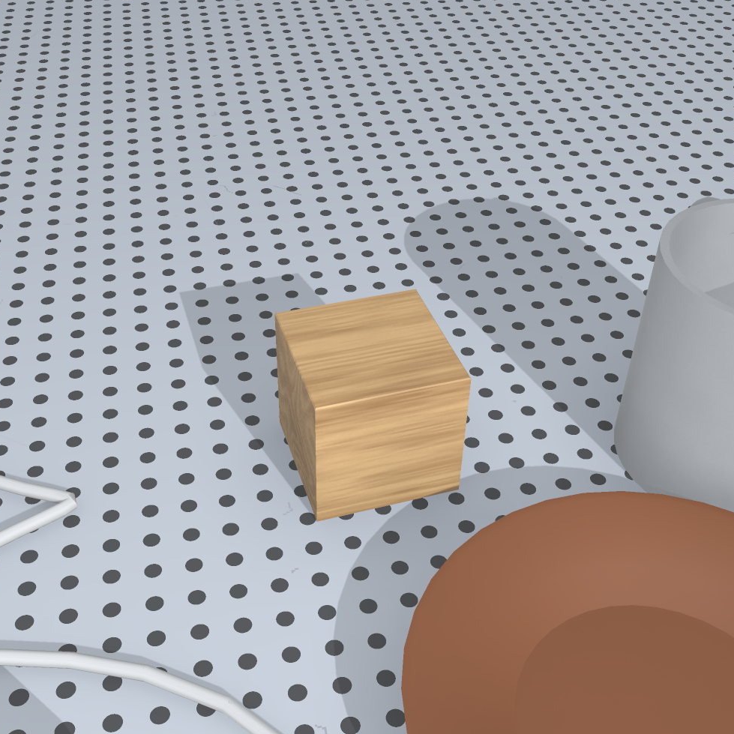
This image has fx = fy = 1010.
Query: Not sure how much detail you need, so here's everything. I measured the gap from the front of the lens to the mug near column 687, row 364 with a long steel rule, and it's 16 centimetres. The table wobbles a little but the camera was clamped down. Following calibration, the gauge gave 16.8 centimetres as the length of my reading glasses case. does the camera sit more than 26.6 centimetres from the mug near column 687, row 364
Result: nope
